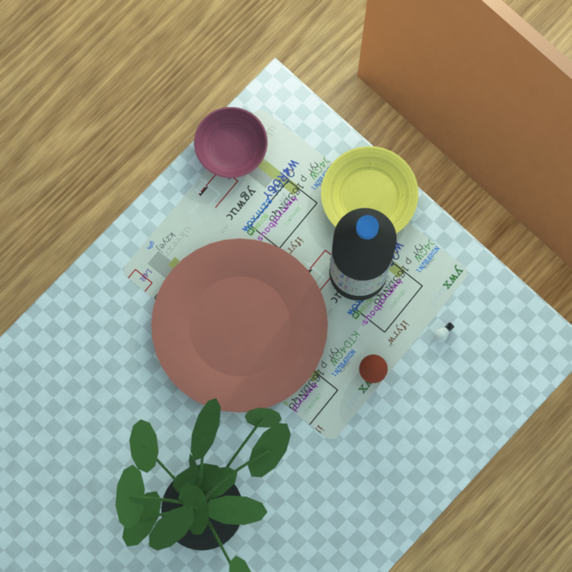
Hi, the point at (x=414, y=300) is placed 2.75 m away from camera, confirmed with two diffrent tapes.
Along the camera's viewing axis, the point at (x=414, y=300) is 2.75 m out.
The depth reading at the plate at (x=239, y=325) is 2.74 m.
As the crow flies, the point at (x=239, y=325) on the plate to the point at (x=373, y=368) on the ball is 0.21 m.
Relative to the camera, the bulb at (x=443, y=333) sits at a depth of 2.72 m.
